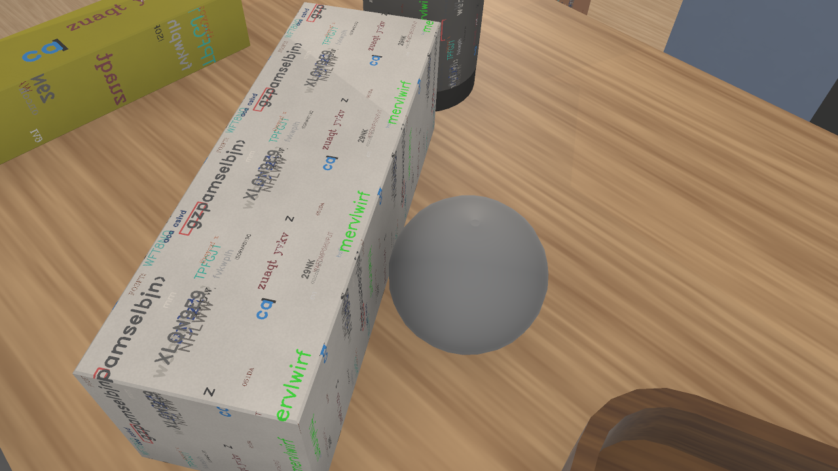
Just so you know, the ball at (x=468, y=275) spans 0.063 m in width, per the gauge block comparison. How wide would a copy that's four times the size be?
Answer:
That comes to 0.252 m.
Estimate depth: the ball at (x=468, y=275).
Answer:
Depth: 0.235 m.
